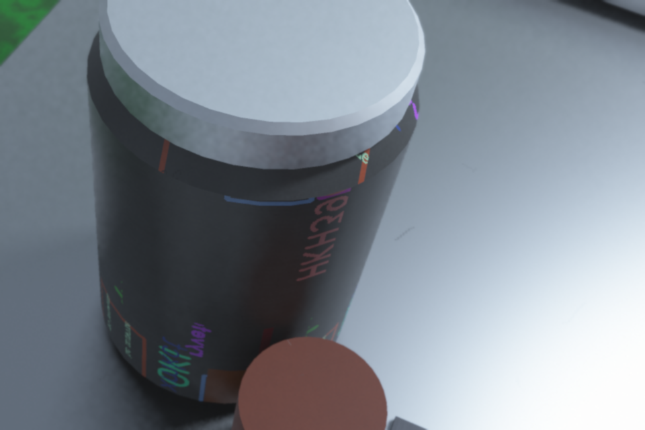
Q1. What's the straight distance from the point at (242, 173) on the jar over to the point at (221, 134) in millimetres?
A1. 13 millimeters

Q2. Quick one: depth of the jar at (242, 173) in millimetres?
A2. 187 millimeters

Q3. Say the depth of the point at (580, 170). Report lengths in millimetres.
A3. 376 millimeters

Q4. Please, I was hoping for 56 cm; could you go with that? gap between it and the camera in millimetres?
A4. 376 millimeters

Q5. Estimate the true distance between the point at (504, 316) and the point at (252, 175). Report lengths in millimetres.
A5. 163 millimeters

